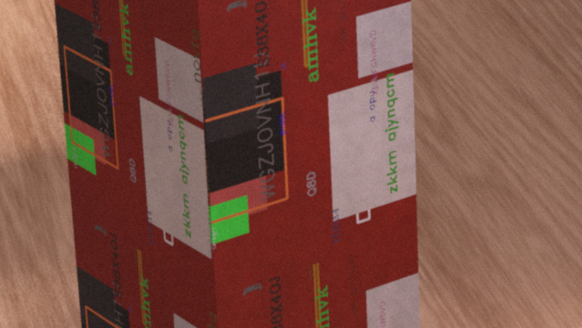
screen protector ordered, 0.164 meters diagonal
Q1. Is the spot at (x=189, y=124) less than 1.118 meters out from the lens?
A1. yes

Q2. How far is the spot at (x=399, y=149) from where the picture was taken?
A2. 0.737 meters

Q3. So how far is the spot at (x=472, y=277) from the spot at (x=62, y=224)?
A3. 0.162 meters

